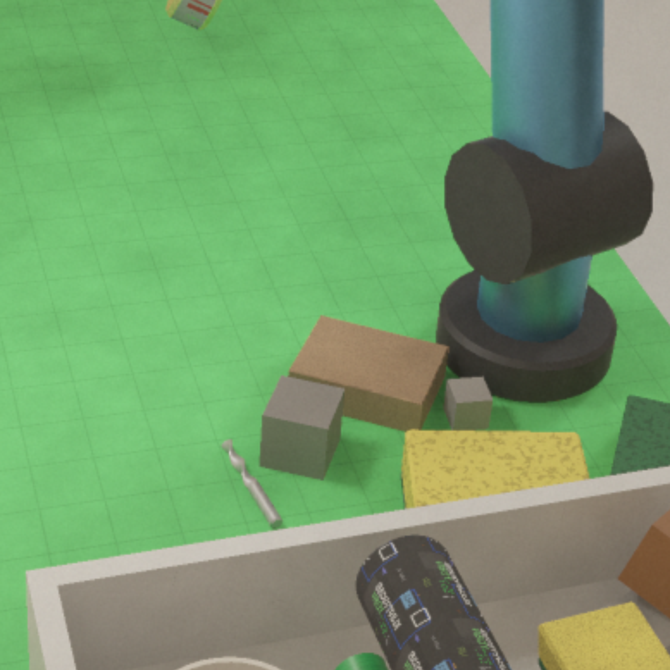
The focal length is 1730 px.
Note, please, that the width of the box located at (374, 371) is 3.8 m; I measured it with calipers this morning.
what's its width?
Roughly 3.8 in. The 3.8 m figure must have the wrong number or unit.
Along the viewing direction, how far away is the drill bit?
Around 41.9 in.
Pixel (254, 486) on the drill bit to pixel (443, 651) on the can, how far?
Around 10.5 in.
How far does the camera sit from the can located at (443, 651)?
Around 32.7 in.
